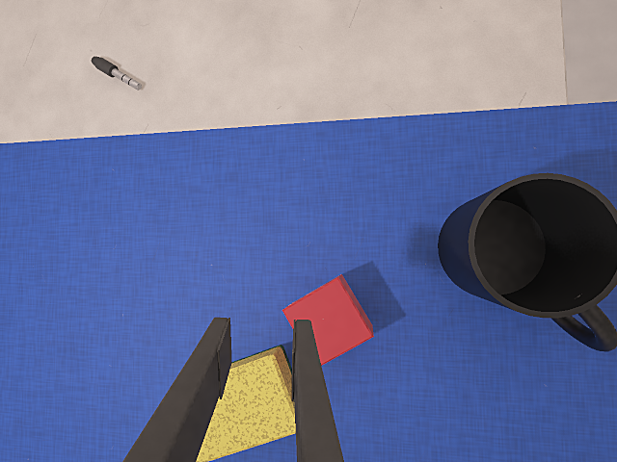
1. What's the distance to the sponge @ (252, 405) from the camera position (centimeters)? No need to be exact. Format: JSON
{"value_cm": 28}
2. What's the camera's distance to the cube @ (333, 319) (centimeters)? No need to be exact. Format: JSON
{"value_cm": 27}
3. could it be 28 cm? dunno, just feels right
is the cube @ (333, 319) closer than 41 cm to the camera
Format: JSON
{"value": true}
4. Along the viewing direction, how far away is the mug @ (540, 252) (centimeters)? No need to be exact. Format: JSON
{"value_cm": 29}
